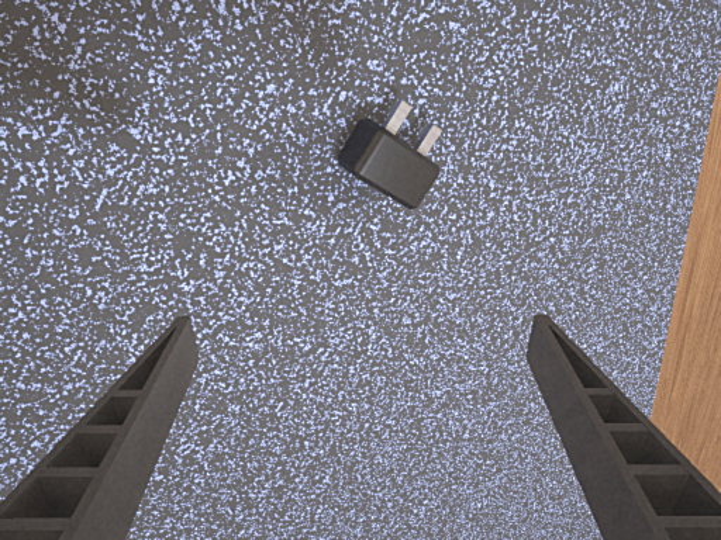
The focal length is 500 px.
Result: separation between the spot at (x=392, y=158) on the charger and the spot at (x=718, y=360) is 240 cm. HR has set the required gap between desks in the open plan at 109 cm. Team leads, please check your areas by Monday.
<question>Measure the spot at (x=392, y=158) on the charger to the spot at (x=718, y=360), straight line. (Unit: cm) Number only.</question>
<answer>240</answer>
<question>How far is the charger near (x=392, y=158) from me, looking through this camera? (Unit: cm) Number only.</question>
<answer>20.1</answer>
